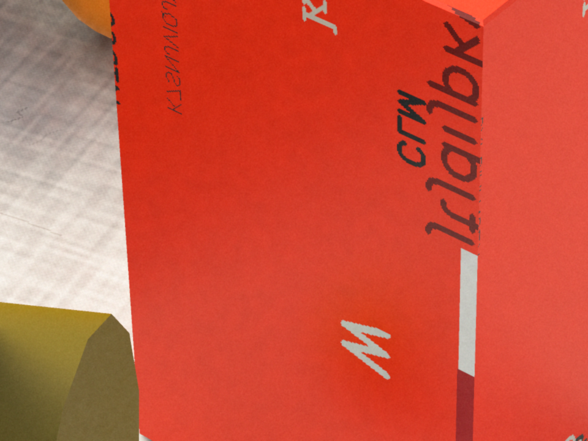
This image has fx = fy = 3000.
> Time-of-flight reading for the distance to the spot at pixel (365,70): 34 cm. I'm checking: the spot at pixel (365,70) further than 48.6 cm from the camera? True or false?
false
